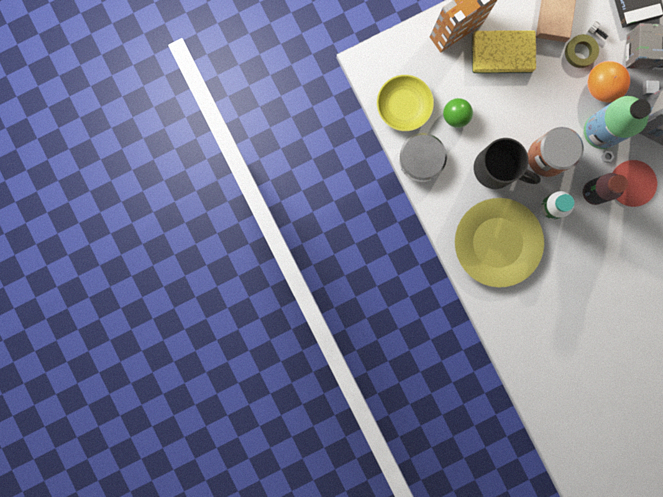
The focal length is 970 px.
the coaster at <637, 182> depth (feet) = 6
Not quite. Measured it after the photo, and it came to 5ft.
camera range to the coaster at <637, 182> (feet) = 5
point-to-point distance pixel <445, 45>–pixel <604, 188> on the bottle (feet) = 1
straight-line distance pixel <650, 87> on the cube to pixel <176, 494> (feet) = 4
